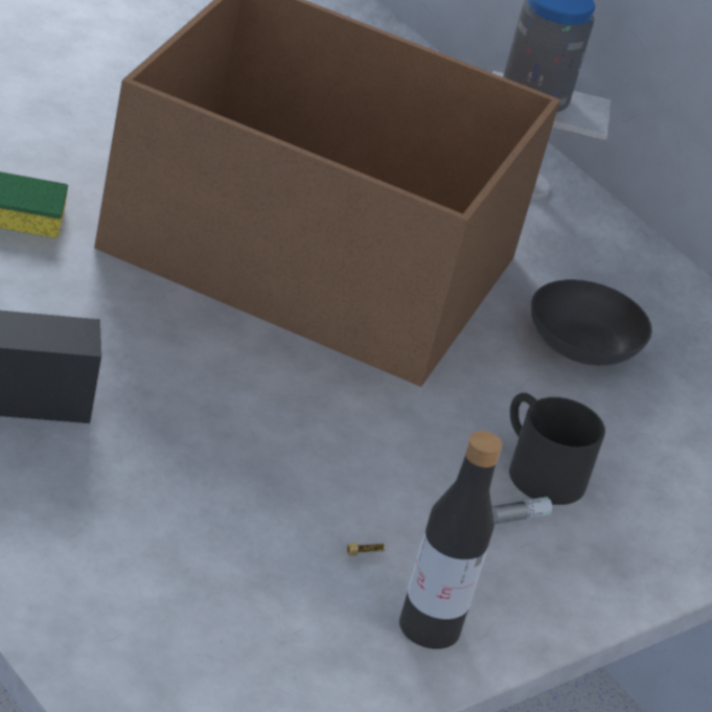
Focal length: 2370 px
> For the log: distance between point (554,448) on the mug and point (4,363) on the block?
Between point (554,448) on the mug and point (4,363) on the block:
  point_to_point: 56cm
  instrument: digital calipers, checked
56cm
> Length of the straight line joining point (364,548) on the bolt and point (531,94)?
roughly 62cm
